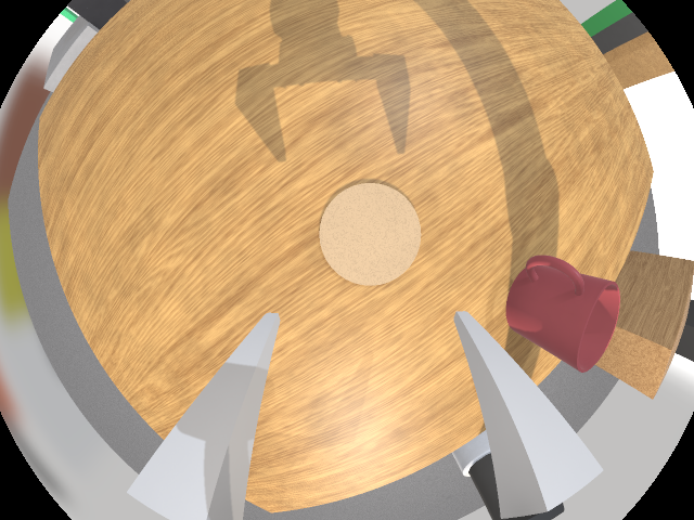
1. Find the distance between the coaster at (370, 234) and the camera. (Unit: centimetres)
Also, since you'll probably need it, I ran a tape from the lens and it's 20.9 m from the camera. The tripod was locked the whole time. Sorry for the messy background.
20.9 m can't be right. It looks like about 20.9 centimeters.
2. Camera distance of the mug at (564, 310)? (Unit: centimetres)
Roughly 14.4 centimeters
